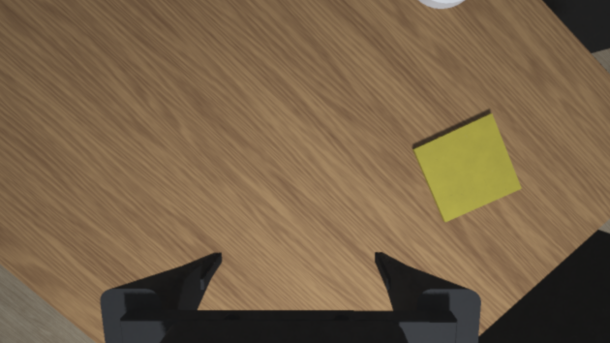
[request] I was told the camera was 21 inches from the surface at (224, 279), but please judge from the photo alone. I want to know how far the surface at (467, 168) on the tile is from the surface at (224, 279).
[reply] 13.8 inches
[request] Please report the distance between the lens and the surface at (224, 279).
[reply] 17.2 inches
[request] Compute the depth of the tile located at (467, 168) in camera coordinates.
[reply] 16 inches
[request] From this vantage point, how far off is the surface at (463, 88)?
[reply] 15.8 inches
